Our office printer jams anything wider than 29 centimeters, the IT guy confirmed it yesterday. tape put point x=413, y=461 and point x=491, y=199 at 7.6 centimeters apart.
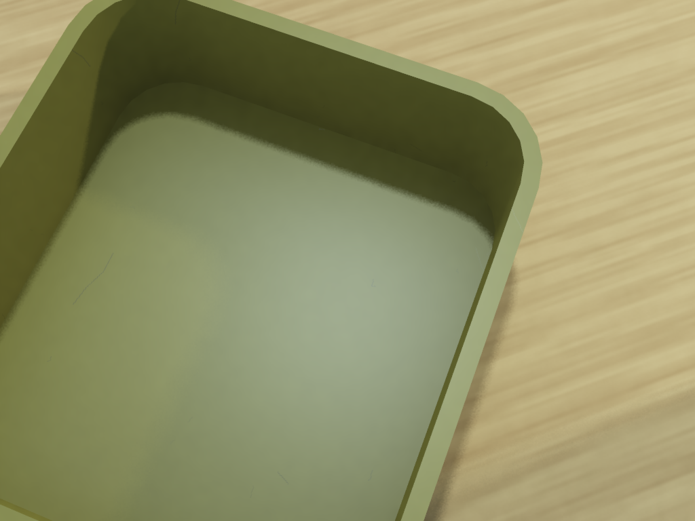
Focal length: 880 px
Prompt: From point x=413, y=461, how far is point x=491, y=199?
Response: It's 7.6 centimeters, as stated.

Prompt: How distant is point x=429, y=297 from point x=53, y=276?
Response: It comes to 10.3 centimeters.

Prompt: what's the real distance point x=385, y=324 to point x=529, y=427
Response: It comes to 4.7 centimeters.

